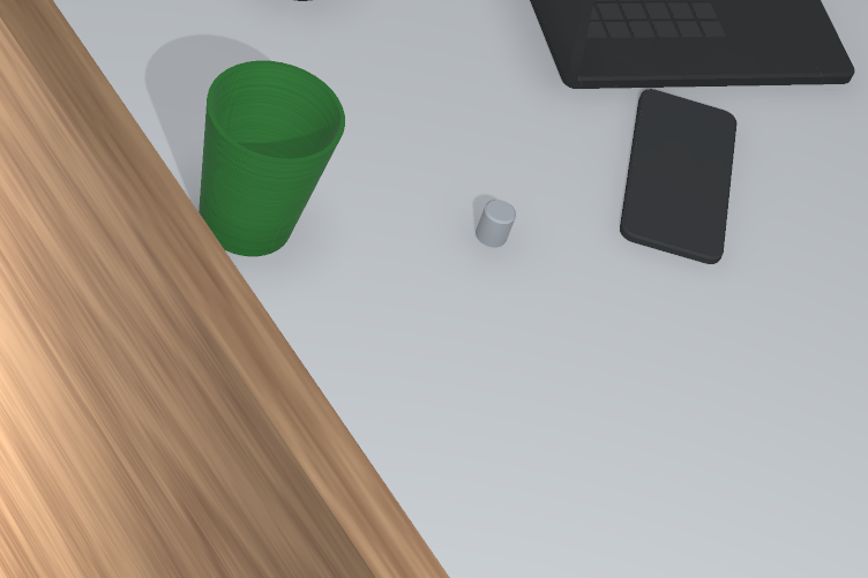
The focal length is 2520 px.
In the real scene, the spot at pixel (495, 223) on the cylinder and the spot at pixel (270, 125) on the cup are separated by 0.16 m, point to point.
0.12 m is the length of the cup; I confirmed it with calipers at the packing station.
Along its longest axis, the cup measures 0.12 m.
